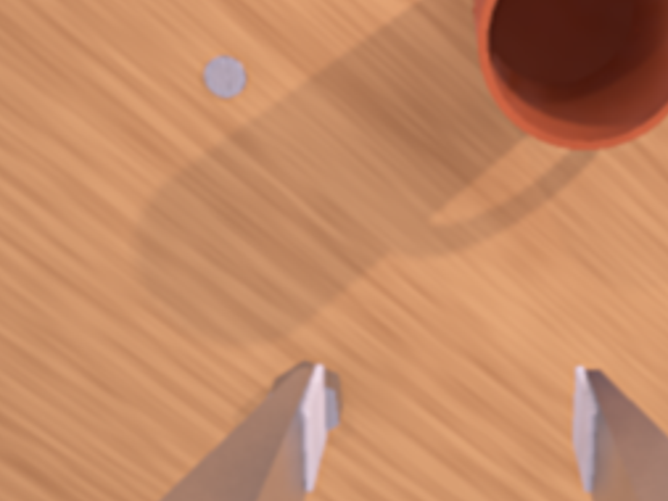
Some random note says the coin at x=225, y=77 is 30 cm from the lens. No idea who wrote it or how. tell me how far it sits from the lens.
Looks like 41.2 cm.
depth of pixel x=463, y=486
Pixel x=463, y=486 sits about 47.4 cm away.
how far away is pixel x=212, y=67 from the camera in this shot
I'd say 41.1 cm.
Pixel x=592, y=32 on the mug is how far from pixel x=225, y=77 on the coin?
Around 16.3 cm.
